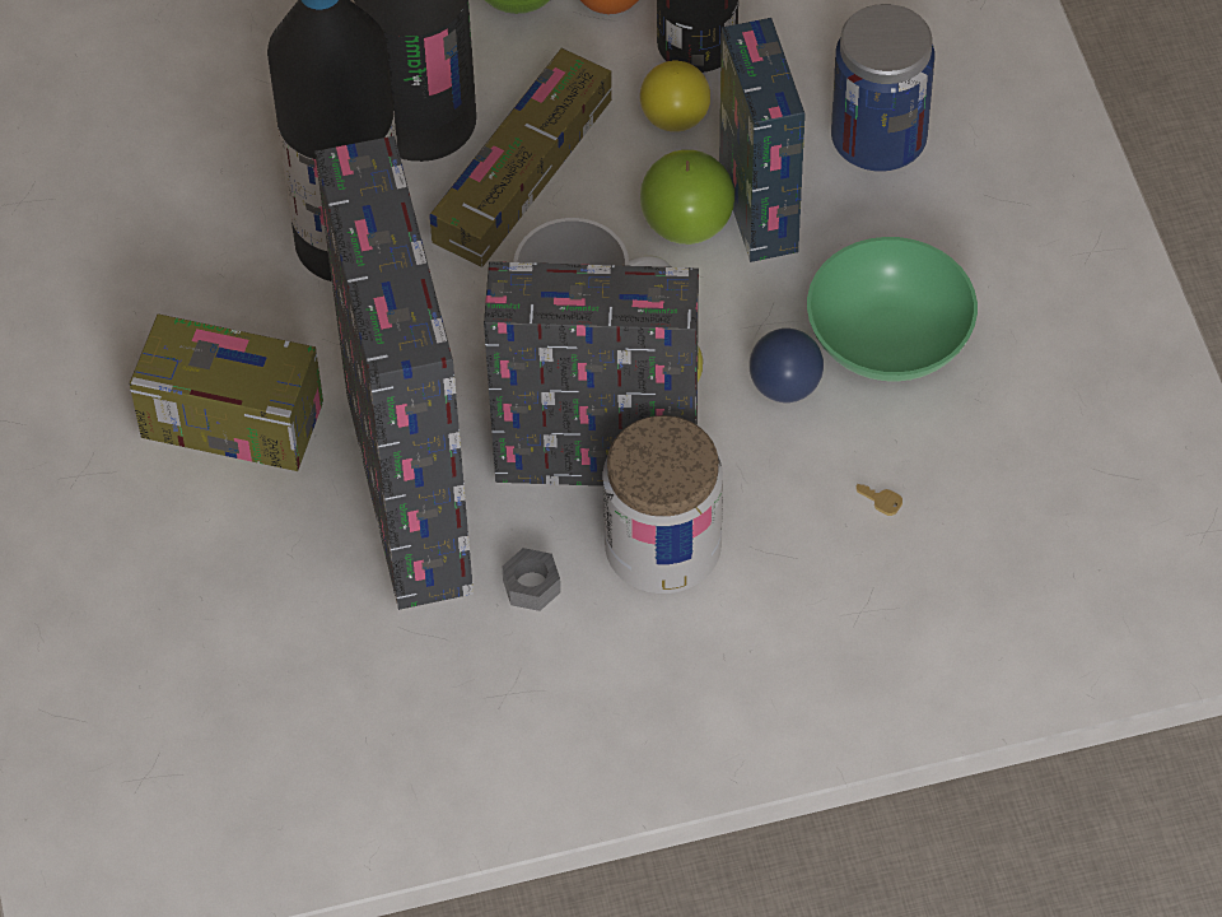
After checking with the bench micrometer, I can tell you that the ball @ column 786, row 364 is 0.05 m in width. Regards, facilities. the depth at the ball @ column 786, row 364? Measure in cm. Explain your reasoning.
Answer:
Physical span = 5.0 cm (given)
Edge pixels: (749, 365), (822, 365)
Span in the image = 822 - 749 = 73 px
Focal length ~ 3690 px
Depth = focal length * physical span / span in the image = 3690 * 5.0 / 73 = 252.7 cm
